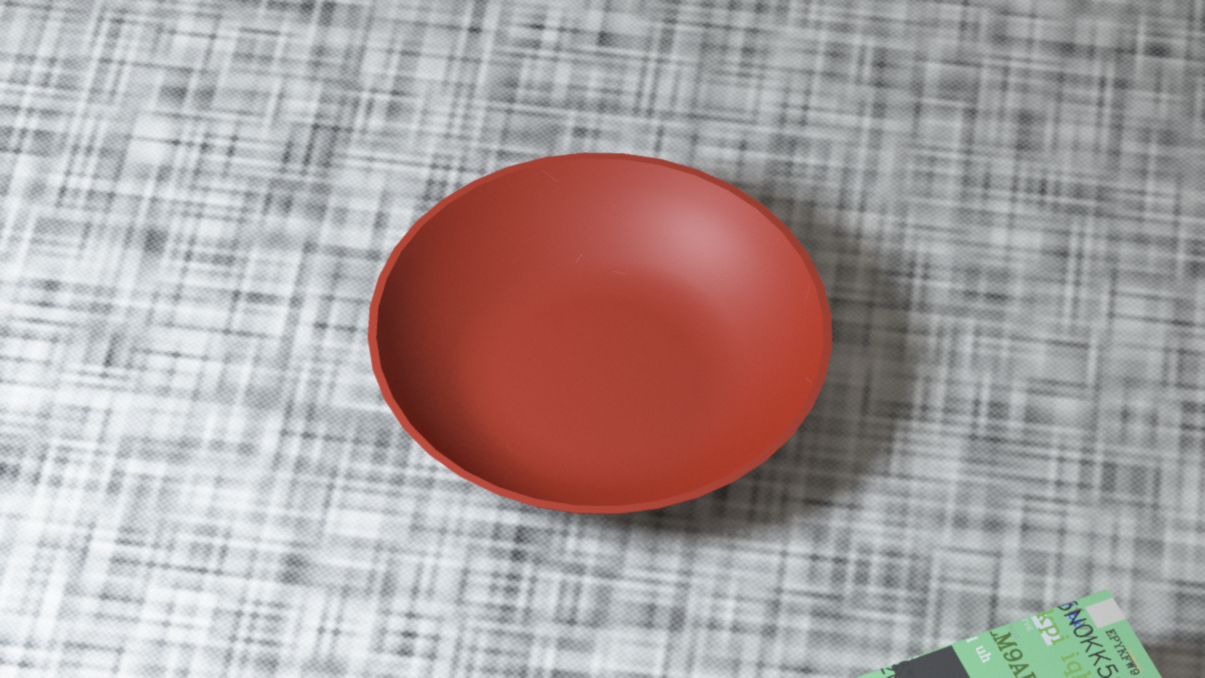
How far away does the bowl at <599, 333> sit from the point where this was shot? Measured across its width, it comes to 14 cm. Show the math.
Real size = 14.0 cm (as stated)
Edges: (367, 333), (831, 333)
Apparent size = 831 - 367 = 464 px
Focal length ≈ 4070 px
Depth = focal length × real size / apparent size = 4070 × 14.0 / 464 = 122.8 cm
